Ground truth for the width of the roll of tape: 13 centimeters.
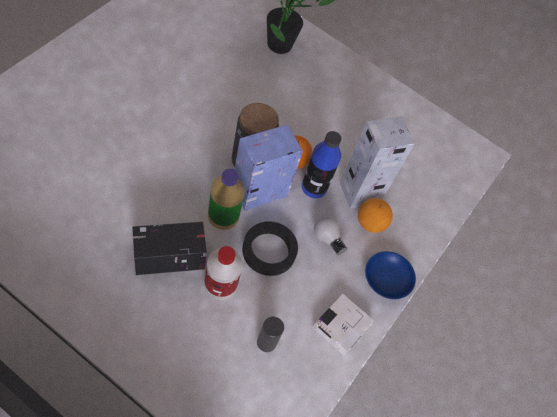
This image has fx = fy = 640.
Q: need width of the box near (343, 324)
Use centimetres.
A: 9.7 centimeters
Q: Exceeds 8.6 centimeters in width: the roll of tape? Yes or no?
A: Yes
